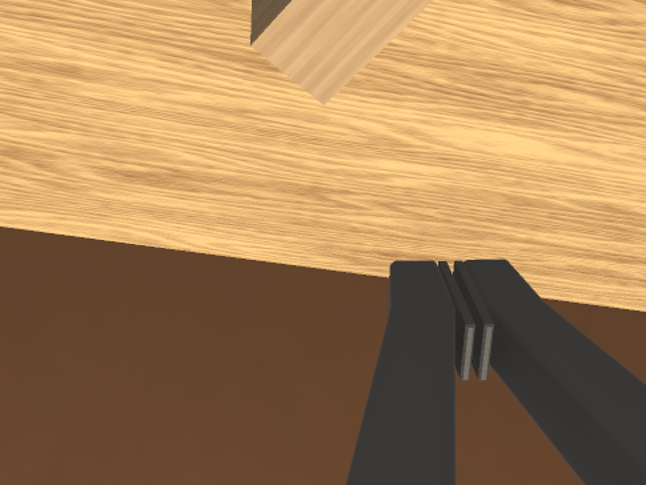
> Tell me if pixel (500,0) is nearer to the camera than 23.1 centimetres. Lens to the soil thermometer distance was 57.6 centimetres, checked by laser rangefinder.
no
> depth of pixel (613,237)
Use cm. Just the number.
47.6
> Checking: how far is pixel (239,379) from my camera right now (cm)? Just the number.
75.9
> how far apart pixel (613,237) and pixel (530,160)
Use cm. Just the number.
9.8
